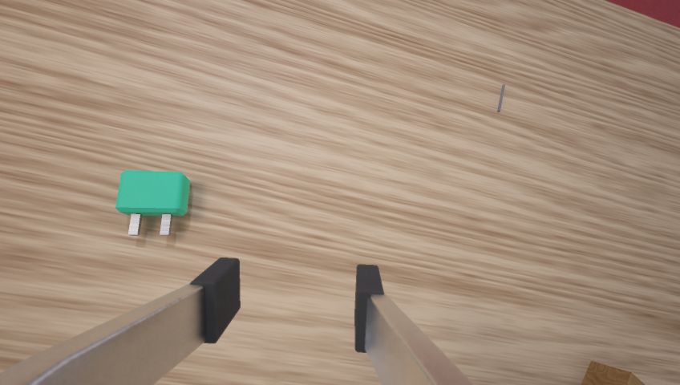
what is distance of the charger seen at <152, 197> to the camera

approx. 227 mm

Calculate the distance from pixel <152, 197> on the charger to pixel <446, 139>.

approx. 285 mm

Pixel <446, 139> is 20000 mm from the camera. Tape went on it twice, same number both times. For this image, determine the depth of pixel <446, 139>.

About 323 mm, going by the photo. Is 20000 mm a typo?

